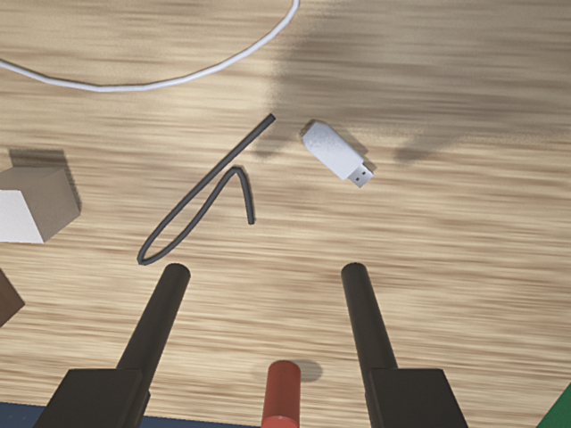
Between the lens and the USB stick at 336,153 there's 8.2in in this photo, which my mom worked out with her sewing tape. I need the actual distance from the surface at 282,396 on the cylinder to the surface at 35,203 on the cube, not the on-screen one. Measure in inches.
10.1in

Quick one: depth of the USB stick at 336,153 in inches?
8.2in

